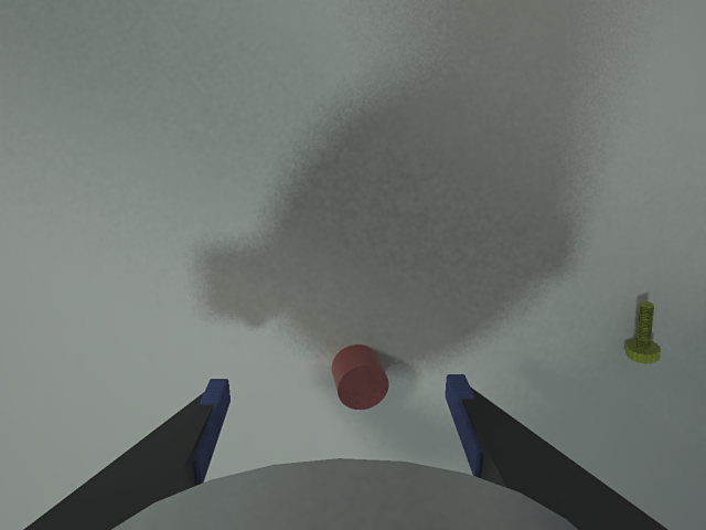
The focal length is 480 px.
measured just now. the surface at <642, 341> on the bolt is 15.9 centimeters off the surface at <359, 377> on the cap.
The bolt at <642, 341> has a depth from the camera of 26.3 centimeters.
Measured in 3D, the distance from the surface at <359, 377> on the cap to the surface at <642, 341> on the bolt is 15.9 centimeters.
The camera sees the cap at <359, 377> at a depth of 22.5 centimeters.
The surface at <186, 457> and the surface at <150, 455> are 1.1 centimeters apart.
